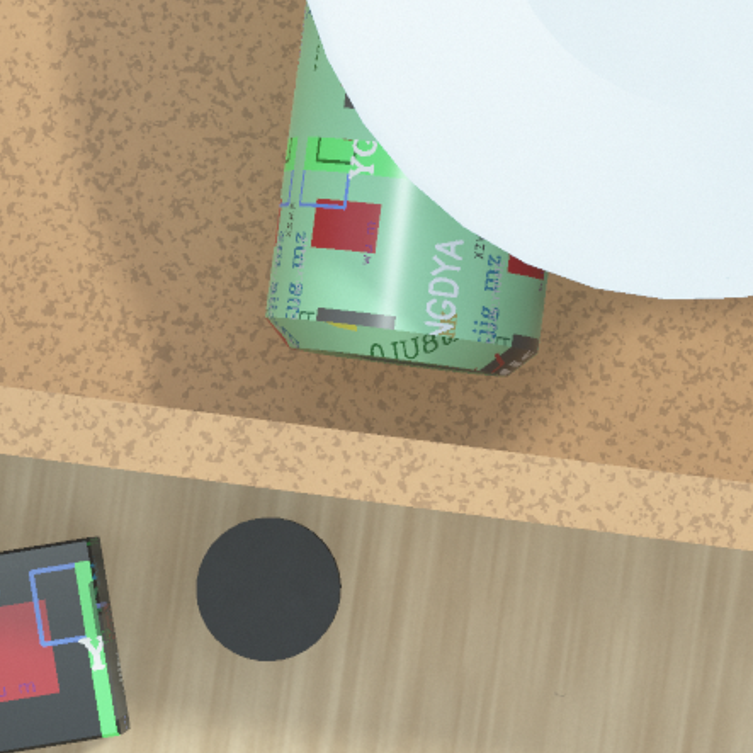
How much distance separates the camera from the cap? approx. 1121 millimeters
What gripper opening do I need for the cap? approx. 33 millimeters
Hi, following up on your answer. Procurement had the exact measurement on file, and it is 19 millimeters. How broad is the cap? 19 millimeters
